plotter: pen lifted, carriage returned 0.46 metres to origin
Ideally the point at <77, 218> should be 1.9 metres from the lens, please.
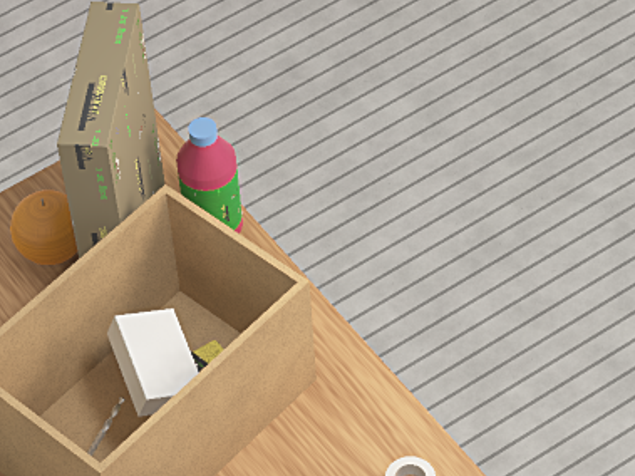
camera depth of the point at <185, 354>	2.41 metres.
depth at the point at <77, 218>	2.45 metres.
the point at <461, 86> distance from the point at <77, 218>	1.65 metres.
